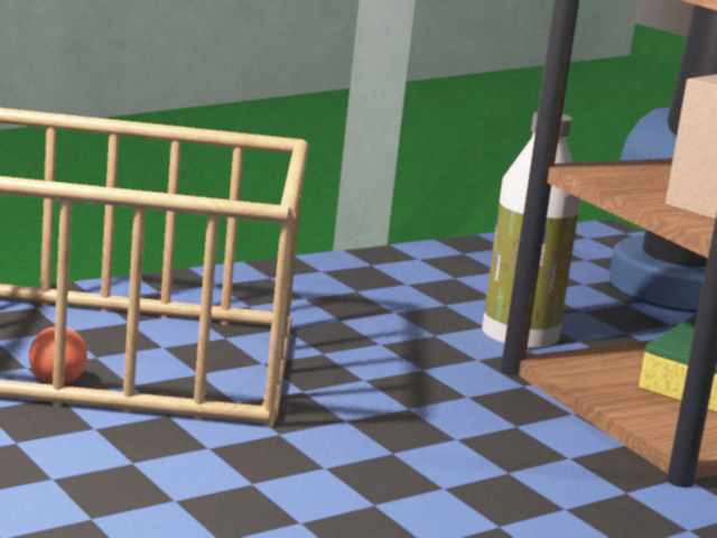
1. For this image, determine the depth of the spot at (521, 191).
About 116.3 cm.
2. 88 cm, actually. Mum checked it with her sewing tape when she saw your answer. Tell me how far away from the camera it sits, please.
88 cm.
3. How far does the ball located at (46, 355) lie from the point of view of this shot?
About 76.4 cm.
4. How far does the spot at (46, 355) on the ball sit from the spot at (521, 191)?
About 29.4 cm.
